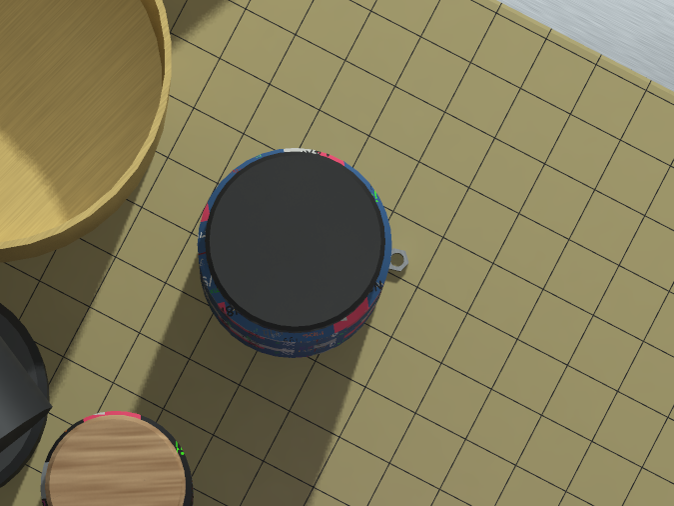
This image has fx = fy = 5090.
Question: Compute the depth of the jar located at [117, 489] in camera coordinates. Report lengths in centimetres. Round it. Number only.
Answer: 223

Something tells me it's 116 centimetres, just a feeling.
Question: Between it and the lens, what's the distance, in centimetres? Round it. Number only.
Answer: 223

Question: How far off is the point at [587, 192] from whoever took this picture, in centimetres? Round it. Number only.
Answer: 235

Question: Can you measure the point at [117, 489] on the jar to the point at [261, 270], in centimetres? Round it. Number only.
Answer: 12

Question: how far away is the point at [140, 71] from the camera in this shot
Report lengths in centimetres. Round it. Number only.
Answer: 235

